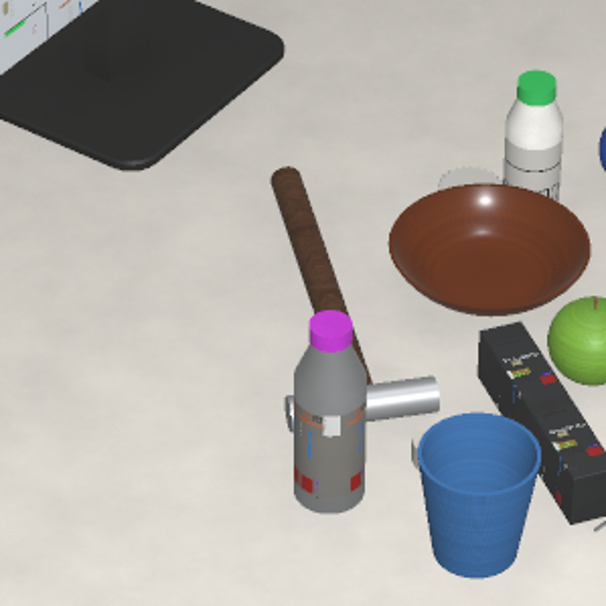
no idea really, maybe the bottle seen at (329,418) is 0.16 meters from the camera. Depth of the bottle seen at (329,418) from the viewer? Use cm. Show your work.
Real size ≈ 4.9 cm
Opposite edges: (294, 412), (365, 412)
Size in pixels = 365 − 294 = 71 px
Focal length ≈ 3450 px
Distance from the camera = focal length × real size ÷ size in pixels = 3450 × 4.9 ÷ 71 = 238.1 cm
